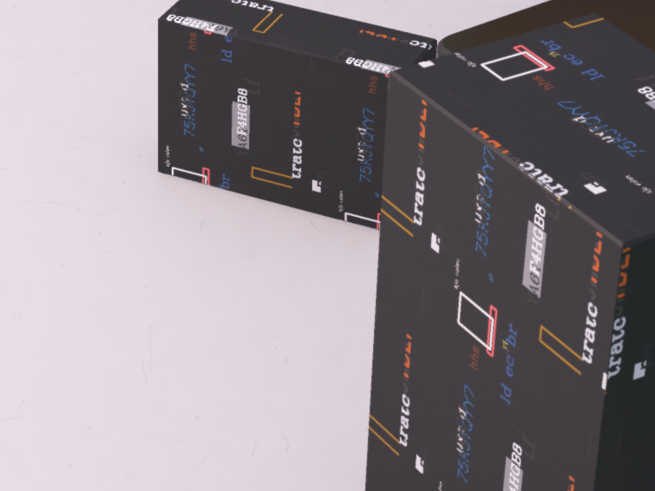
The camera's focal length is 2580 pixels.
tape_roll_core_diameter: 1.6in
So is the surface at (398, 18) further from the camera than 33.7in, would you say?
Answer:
Yes
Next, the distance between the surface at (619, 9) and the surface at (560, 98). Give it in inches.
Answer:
14.9
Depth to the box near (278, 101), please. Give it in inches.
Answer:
34.9
